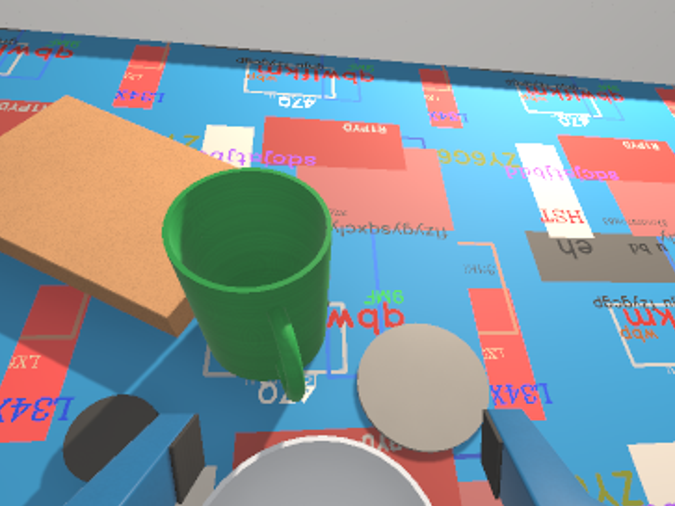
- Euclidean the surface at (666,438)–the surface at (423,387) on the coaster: 7 inches
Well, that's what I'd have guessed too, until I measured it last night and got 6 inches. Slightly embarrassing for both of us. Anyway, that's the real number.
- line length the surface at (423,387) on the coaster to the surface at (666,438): 6 inches
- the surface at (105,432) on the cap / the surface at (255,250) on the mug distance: 5 inches
